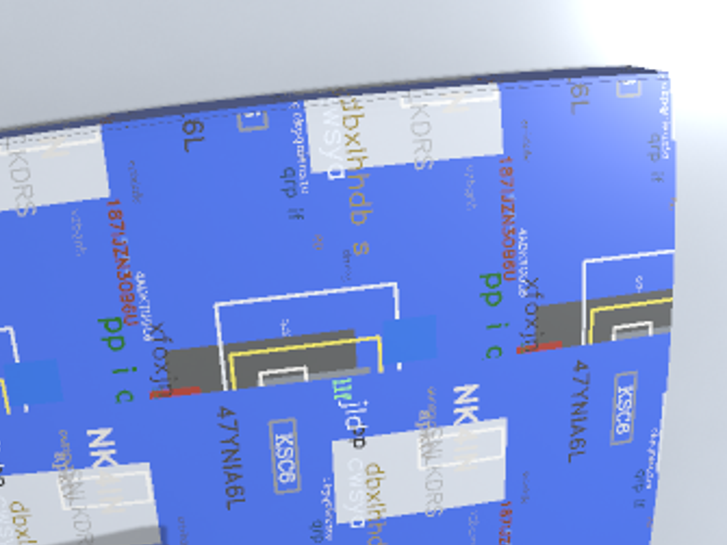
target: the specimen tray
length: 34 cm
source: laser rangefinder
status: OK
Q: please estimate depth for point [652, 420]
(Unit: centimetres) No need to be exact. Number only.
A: 19
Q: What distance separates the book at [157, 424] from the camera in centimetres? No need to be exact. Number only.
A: 17
